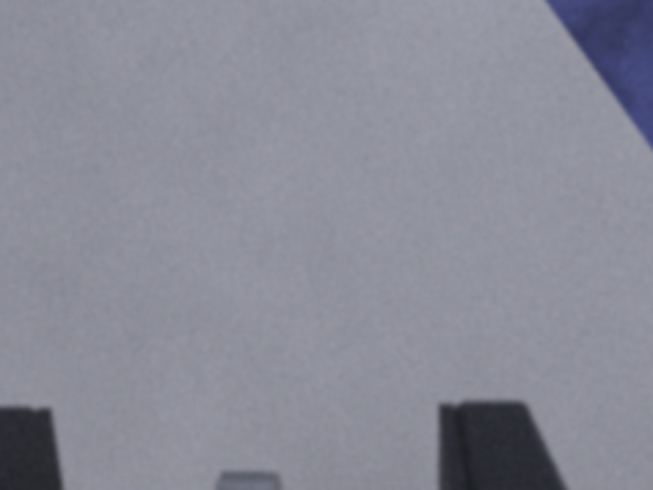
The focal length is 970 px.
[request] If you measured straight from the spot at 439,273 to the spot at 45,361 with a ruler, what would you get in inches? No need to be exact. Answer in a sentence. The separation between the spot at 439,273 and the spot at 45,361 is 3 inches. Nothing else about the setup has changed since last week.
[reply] The 3D distance between the spot at 439,273 and the spot at 45,361 comes to 3 inches.
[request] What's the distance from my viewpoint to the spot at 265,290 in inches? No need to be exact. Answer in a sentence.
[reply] Seen from the camera, the spot at 265,290 lies at a depth of 7 inches.
